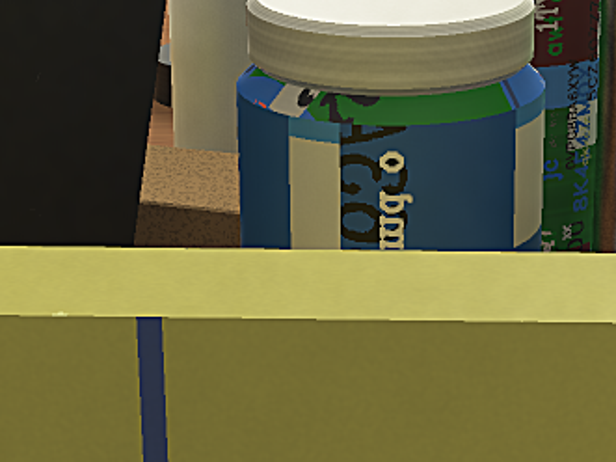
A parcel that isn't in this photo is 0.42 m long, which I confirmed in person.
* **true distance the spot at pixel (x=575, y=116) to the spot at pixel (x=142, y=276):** 0.447 m
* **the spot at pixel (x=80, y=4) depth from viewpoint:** 0.552 m
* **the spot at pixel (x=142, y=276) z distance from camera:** 0.216 m
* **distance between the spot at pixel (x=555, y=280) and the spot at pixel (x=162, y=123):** 0.68 m
